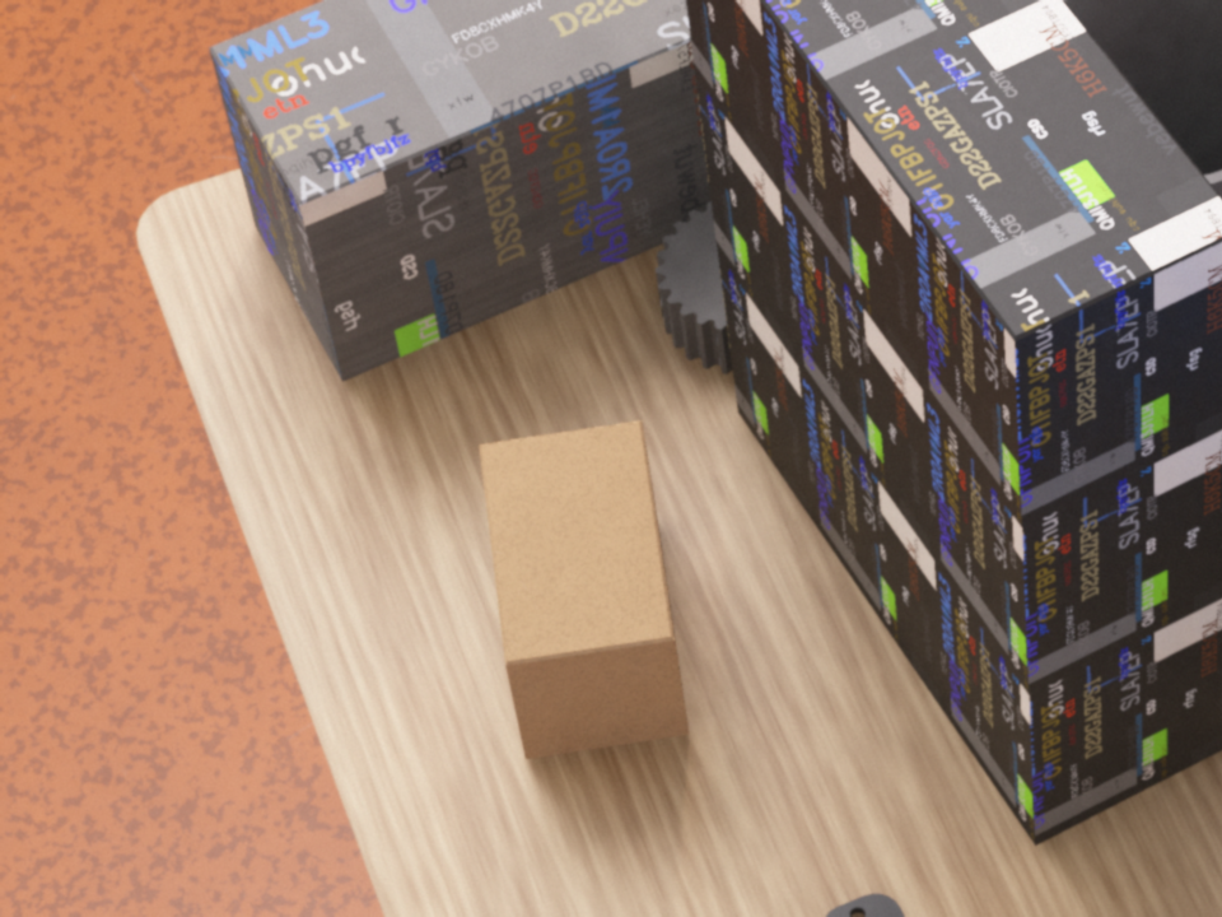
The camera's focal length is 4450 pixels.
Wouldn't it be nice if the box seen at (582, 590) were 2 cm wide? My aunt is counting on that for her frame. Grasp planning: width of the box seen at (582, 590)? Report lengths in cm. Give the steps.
Distance ≈ 111.9 cm
Endpoints: (498, 602), (665, 577)
Size in the image = sqrt((665 - 498)^2 + (602 - 577)^2) = 169 px
True size = distance * size in the image / focal length = 111.9 * 169 / 4450 = 4.2 cm
